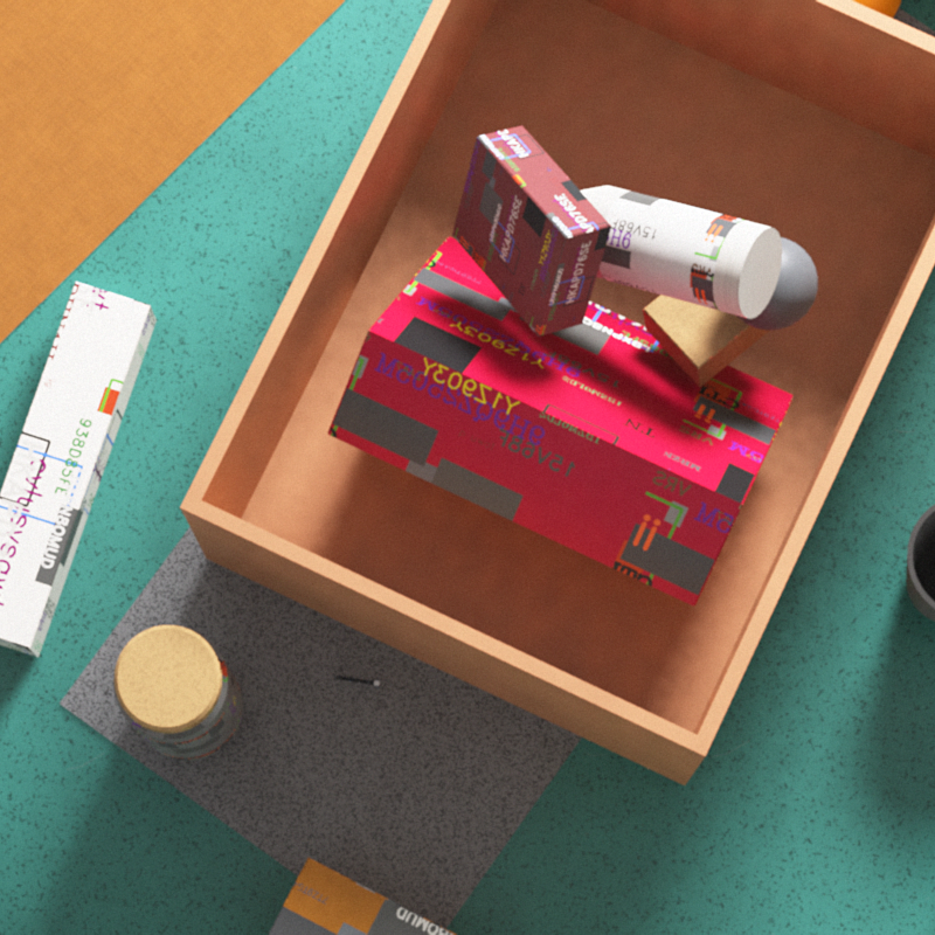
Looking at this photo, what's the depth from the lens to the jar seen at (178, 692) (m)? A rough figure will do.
I'd say 1.7 meters.
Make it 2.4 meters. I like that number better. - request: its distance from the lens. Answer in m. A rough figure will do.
About 1.7 meters from the camera.
